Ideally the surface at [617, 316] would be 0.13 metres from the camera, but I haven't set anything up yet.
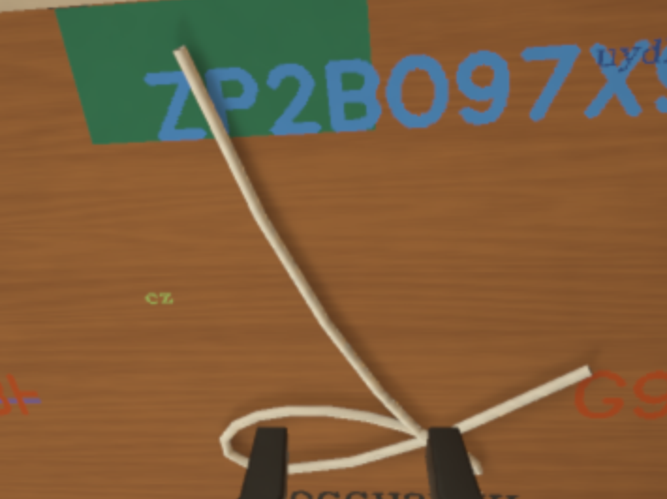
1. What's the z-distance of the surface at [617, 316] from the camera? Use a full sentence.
Along the camera's viewing axis, the surface at [617, 316] is 0.197 metres out.
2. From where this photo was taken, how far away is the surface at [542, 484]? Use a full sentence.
In camera coordinates, the surface at [542, 484] has a depth of 0.234 metres.
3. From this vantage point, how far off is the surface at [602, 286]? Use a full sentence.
The distance from the camera to the surface at [602, 286] is 0.193 metres.
